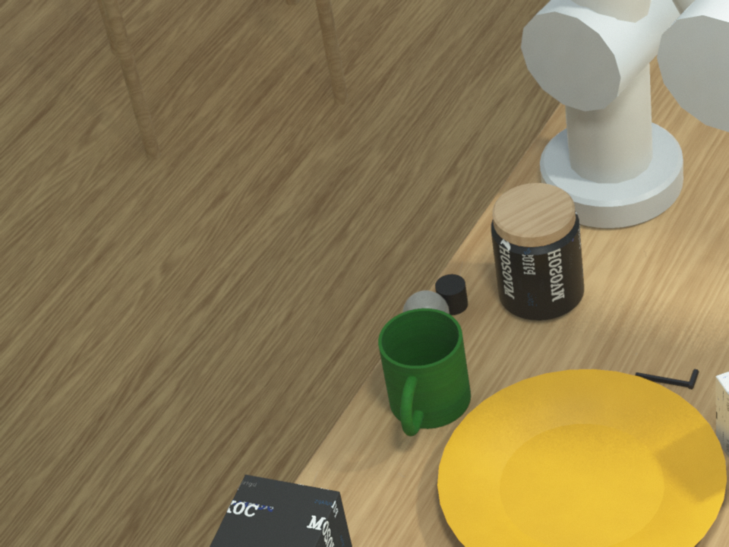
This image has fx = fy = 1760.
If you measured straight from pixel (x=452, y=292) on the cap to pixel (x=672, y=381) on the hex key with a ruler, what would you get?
0.22 meters
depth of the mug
1.5 meters
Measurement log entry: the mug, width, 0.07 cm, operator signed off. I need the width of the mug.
That 0.07 cm doesn't fit this picture. I'd estimate 0.07 meters.
